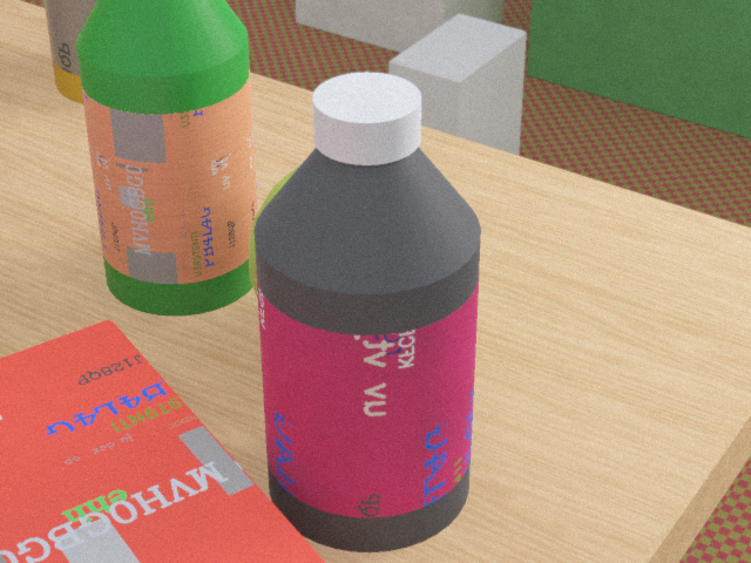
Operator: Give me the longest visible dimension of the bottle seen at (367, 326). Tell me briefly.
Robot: The true length of the bottle seen at (367, 326), not its pixel size, is 5.9 in.
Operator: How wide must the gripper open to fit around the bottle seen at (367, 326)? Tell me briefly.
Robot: Edge to edge, the bottle seen at (367, 326) spans 2.5 in.
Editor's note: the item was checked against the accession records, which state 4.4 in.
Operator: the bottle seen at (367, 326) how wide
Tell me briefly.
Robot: The bottle seen at (367, 326) has a width of 4.4 in.
